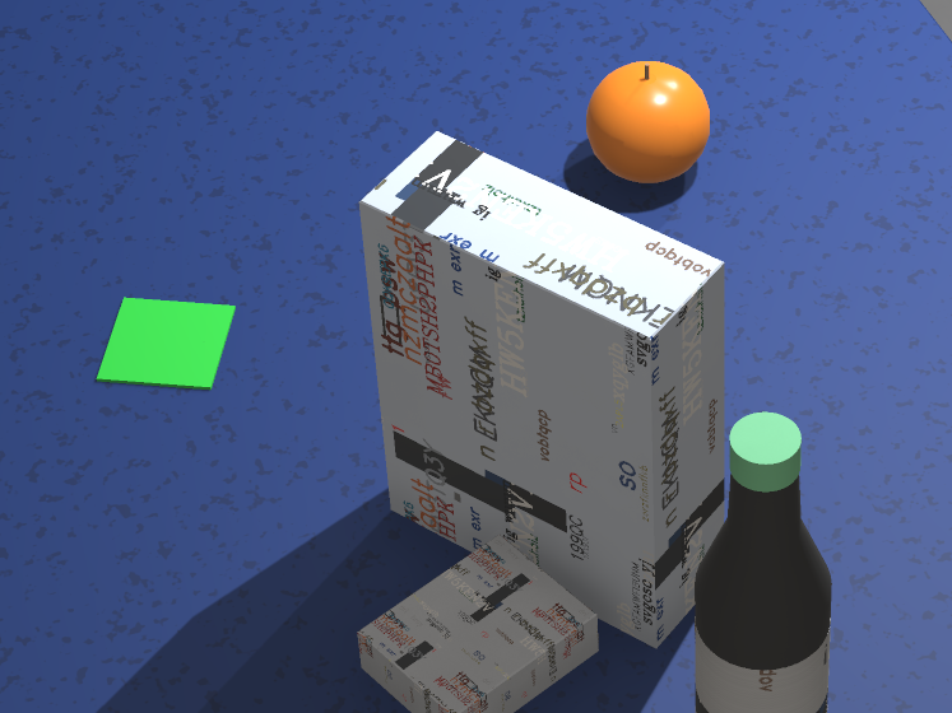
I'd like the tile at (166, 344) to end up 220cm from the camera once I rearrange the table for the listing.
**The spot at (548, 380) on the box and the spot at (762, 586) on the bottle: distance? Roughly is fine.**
16cm.

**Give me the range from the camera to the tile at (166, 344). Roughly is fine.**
172cm.

